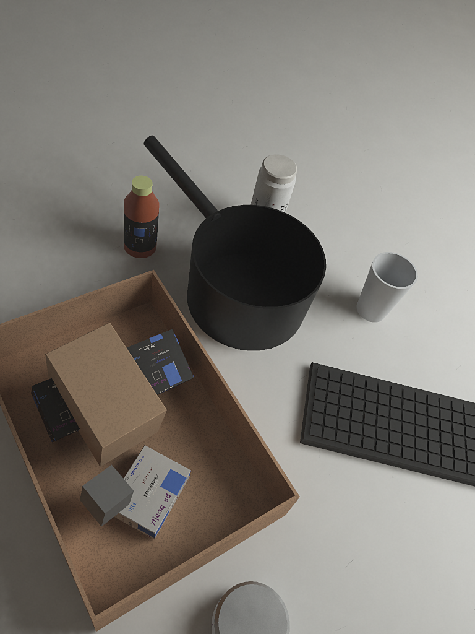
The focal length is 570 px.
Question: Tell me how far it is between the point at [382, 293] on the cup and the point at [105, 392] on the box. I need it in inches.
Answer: about 17.8 inches

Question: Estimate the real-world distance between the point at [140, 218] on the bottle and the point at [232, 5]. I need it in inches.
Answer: about 35.4 inches

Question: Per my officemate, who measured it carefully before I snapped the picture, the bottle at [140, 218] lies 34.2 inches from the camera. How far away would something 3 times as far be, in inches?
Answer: 102.6 inches

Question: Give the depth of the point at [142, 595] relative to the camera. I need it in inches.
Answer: about 23.9 inches

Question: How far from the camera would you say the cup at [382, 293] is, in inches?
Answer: about 34.3 inches

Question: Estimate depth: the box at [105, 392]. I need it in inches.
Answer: about 25.4 inches

